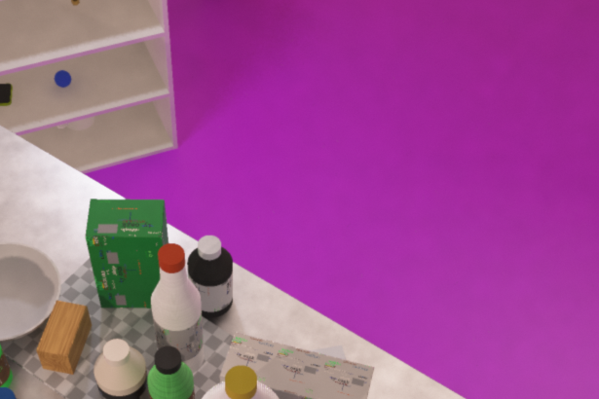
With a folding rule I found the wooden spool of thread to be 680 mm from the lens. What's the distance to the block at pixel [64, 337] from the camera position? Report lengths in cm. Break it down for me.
True span ≈ 5.4 cm
Edge pixels: (45, 329), (84, 344)
Span in pixels = √((84 − 45)² + (344 − 329)²) = 42 px
Focal length ≈ 880 px
Depth = focal length × true span ÷ span in pixels = 880 × 5.4 ÷ 42 = 113.1 cm
